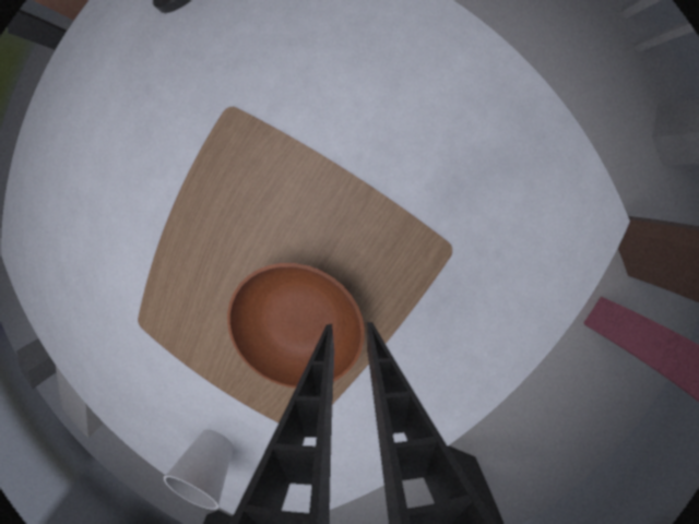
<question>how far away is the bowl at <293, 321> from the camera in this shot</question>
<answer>25.3 centimetres.</answer>
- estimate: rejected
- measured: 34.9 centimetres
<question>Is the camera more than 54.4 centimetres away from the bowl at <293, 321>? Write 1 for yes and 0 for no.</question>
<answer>0</answer>
